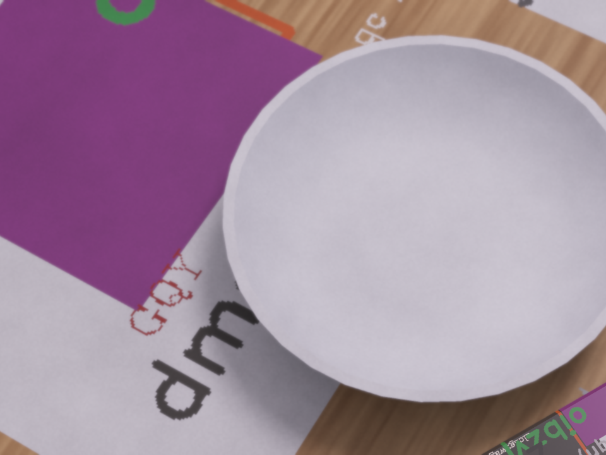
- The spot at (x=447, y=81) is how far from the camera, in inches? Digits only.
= 17
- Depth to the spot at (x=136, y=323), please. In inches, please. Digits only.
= 16.3
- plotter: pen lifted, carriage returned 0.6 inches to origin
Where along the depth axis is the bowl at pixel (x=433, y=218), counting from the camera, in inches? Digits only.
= 16.5
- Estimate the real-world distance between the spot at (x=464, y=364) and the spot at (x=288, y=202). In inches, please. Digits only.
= 2.7
